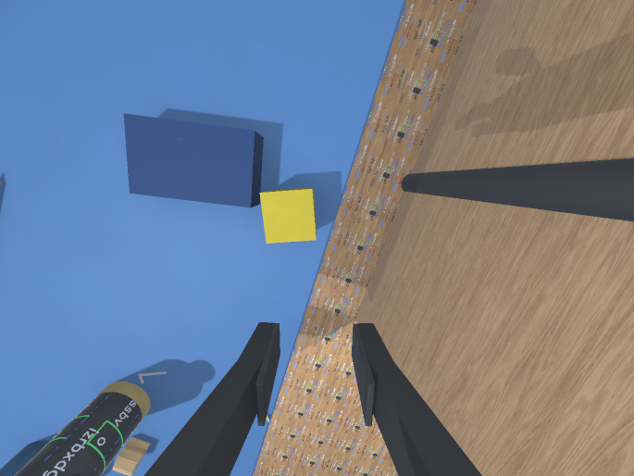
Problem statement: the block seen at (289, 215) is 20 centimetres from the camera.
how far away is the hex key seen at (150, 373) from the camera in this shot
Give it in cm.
29
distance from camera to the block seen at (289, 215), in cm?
20
